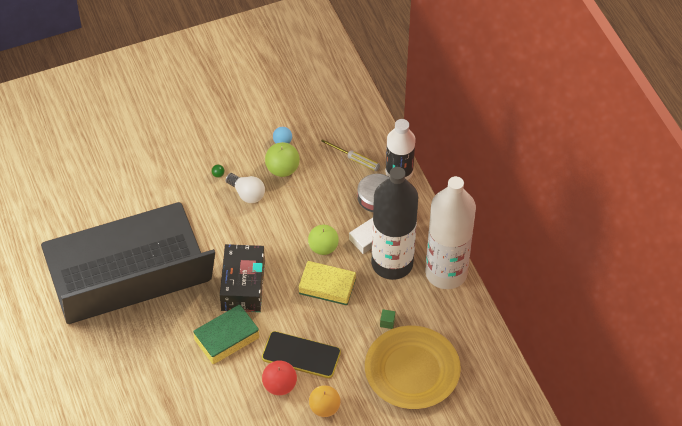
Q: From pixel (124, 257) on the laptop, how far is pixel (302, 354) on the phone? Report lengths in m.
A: 0.44 meters.
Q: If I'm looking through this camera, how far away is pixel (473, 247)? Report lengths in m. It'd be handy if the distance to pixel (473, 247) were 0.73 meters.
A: 4.18 meters.
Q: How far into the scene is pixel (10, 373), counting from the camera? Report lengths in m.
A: 3.24 meters.
